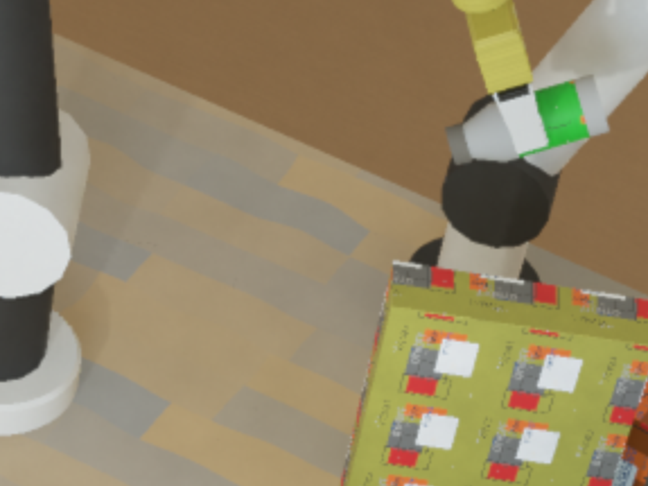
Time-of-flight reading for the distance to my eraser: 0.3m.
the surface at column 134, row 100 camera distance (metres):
2.5
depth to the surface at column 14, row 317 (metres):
2.1
